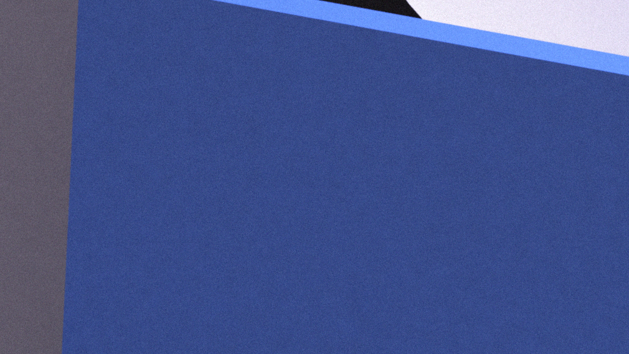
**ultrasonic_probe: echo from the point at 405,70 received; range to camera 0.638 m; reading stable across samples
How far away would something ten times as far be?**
6.38 m

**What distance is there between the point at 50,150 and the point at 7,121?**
around 0.021 m

